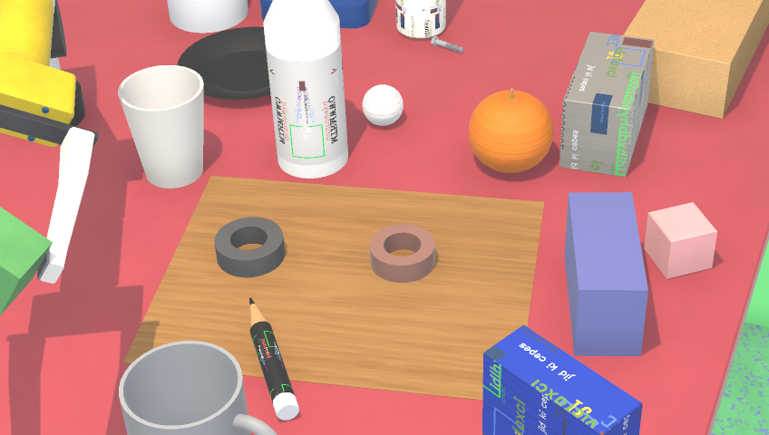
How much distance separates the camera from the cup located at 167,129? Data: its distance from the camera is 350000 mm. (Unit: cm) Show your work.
350000 mm can't be right, so I'll go by the picture.
Real span: about 6.5 cm
Edge pixels: (130, 126), (202, 126)
Span in pixels = 202 - 130 = 72 px
Focal length: about 1330 px
Distance from the camera = focal length * real span / span in pixels = 1330 * 6.5 / 72 = 120.1 cm
